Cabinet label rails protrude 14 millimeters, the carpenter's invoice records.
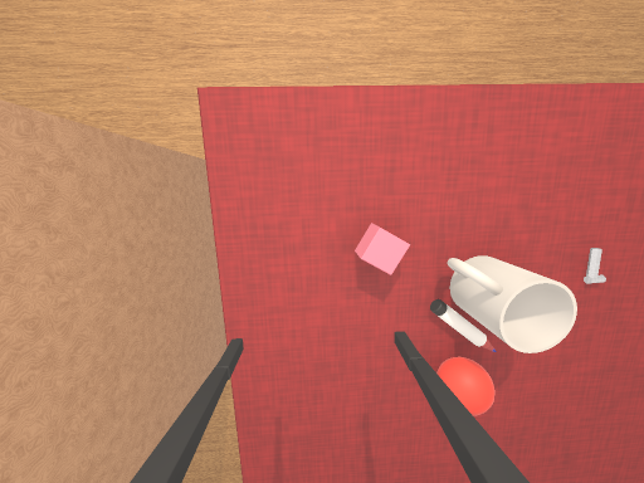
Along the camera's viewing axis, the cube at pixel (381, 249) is 240 millimeters out.
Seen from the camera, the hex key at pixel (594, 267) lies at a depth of 286 millimeters.
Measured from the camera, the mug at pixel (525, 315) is 258 millimeters away.
